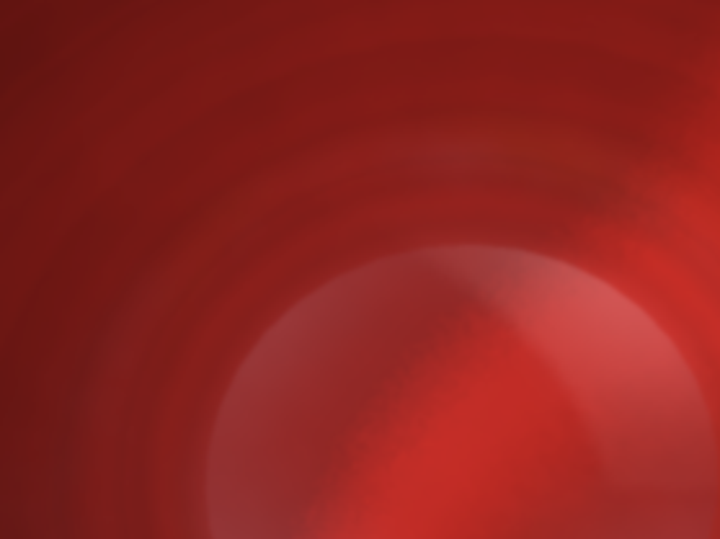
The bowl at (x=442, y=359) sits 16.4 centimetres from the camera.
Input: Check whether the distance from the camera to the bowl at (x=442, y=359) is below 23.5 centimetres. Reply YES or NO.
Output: YES
